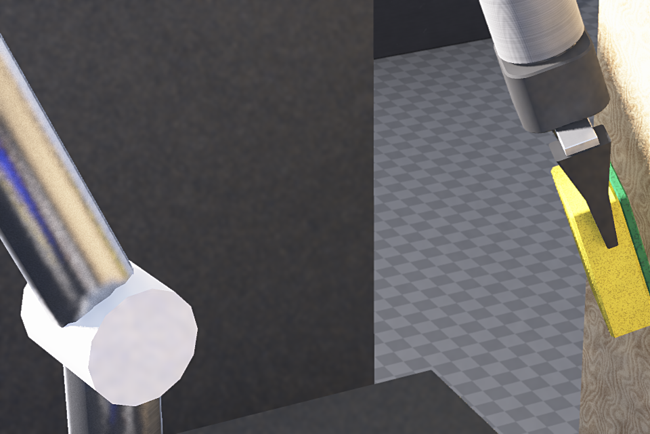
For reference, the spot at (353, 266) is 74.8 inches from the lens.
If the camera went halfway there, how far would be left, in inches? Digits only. 37.4
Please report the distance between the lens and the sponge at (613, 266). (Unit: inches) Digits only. 64.3
